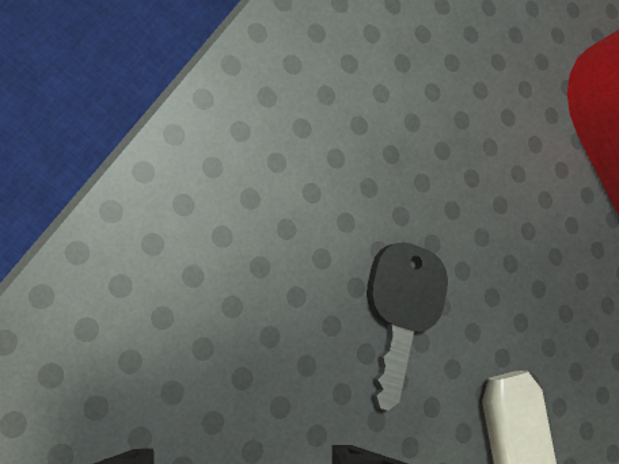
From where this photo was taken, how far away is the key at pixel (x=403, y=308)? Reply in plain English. The key at pixel (x=403, y=308) is at a depth of 19.1 cm.
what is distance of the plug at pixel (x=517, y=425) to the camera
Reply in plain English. Seen from the camera, the plug at pixel (x=517, y=425) lies at a depth of 19.6 cm.
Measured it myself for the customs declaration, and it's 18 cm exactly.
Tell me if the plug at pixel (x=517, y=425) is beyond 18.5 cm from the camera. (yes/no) no
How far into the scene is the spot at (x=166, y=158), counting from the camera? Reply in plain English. The depth of the spot at (x=166, y=158) is 15.6 cm.
